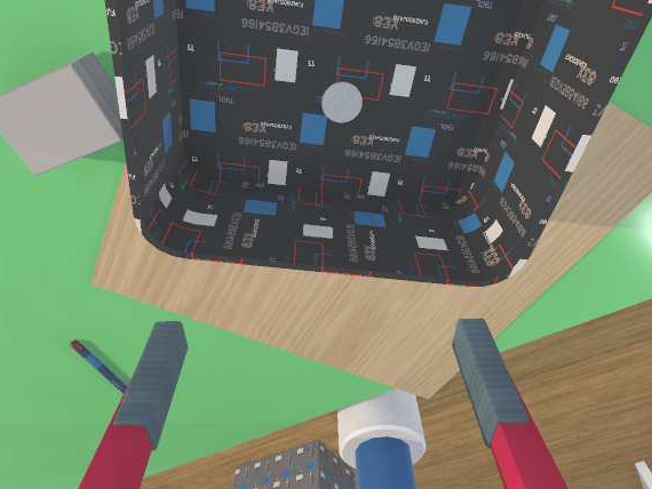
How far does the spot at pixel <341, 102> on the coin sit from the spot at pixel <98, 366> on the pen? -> 32.3 centimetres
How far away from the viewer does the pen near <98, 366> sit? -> 40.5 centimetres
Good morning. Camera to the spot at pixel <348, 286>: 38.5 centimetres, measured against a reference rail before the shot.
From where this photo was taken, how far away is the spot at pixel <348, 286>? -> 38.5 centimetres
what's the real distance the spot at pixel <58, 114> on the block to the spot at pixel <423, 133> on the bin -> 22.7 centimetres
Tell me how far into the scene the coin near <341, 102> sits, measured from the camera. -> 28.8 centimetres
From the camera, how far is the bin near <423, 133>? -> 30.3 centimetres
